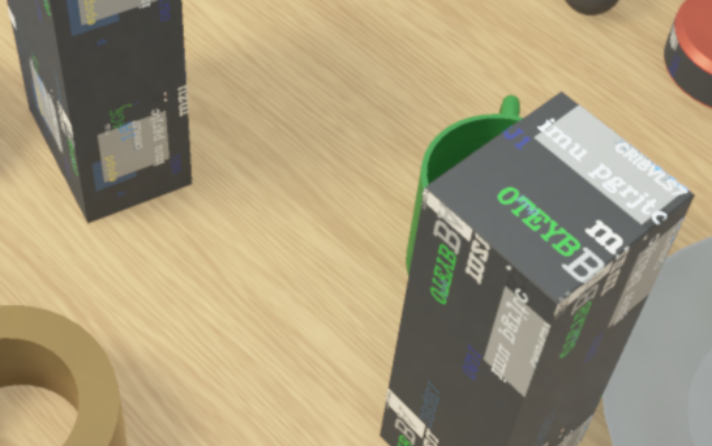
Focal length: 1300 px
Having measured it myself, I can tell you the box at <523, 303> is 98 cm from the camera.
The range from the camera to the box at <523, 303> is 98 cm.
